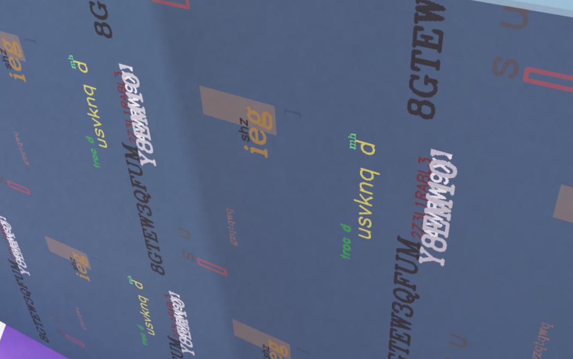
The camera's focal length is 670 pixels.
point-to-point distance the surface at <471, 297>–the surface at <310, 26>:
71 millimeters
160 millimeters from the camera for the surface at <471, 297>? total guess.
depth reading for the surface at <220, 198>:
180 millimeters
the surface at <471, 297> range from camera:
152 millimeters
